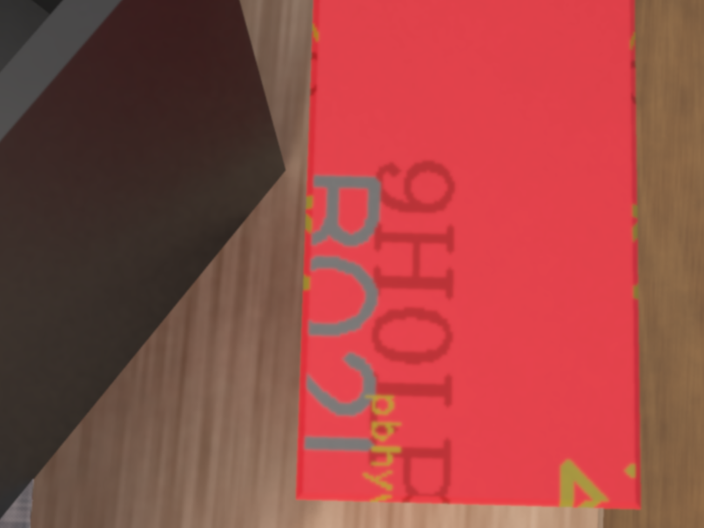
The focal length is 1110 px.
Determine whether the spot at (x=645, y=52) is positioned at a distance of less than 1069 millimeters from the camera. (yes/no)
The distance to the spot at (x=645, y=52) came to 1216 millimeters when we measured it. no
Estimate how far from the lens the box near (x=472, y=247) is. 152 millimeters
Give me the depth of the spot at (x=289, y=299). 385 millimeters
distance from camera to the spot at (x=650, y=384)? 1160 millimeters
